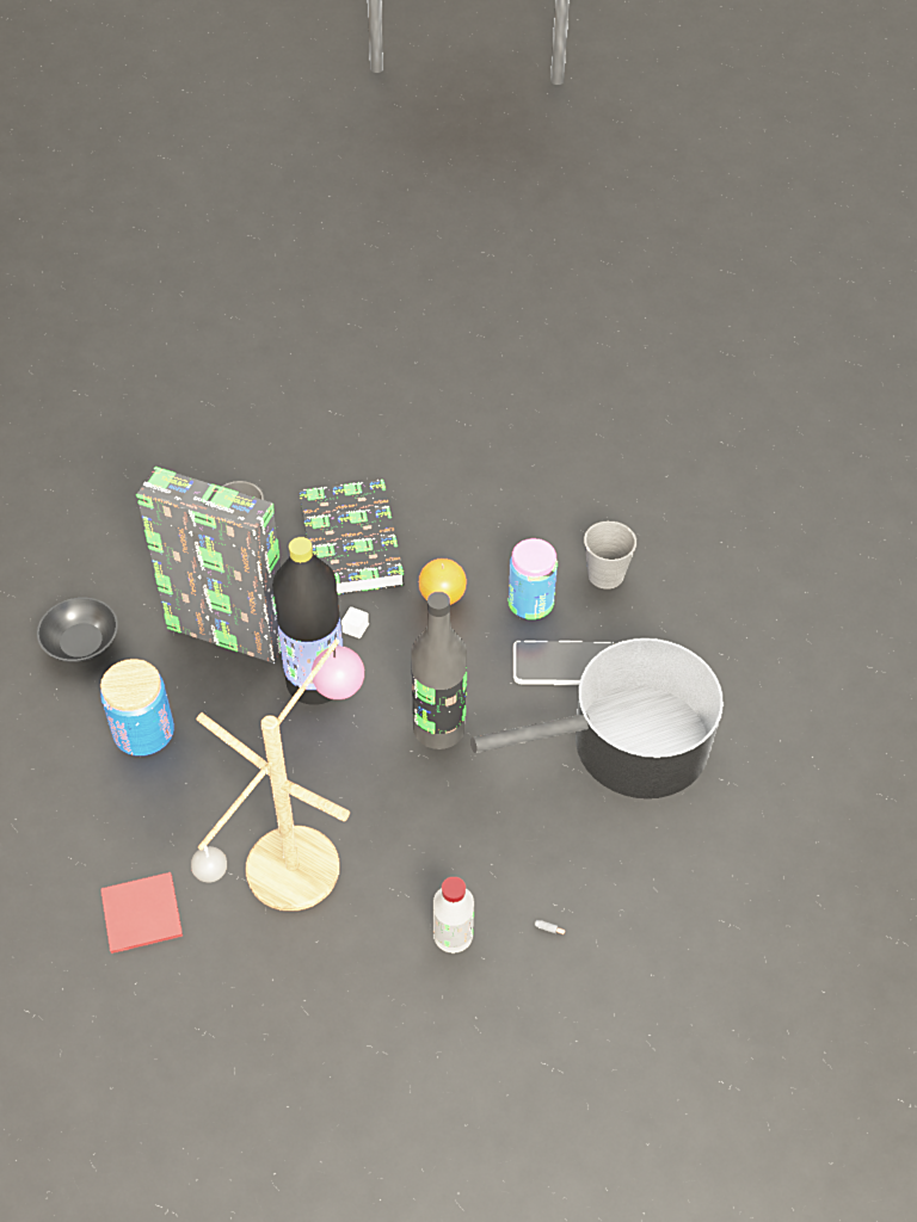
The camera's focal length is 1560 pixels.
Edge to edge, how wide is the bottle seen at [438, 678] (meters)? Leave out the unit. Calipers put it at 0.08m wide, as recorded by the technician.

0.08

